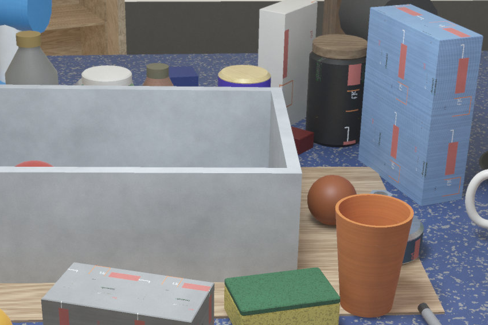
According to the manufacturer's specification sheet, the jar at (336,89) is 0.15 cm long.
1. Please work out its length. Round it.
Roughly 0.15m. The 0.15 cm figure must have the wrong number or unit.
